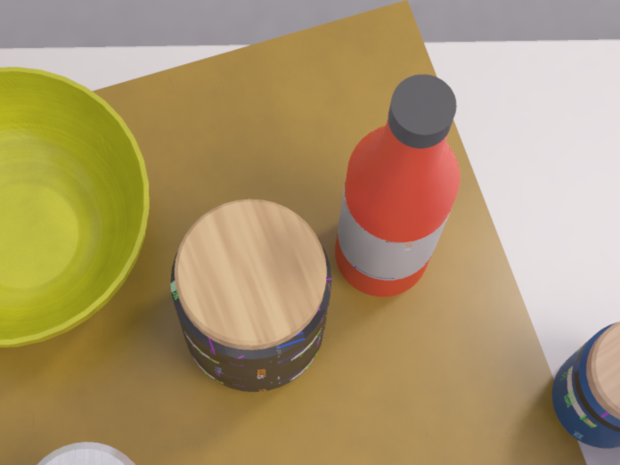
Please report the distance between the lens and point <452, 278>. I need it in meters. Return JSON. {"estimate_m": 0.78}
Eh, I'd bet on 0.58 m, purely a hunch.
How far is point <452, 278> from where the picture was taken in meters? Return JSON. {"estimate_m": 0.78}
